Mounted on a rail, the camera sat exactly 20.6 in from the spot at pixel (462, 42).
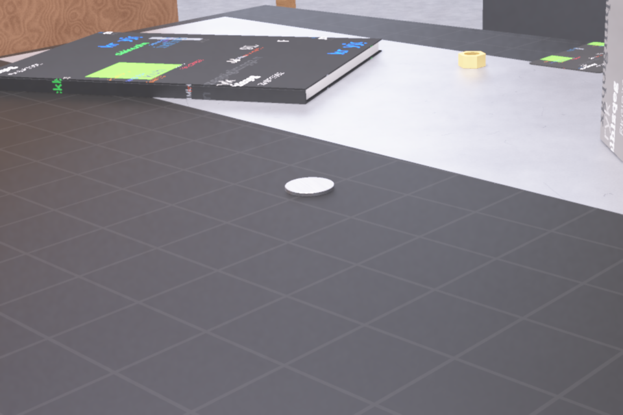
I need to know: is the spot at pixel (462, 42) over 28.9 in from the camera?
nope
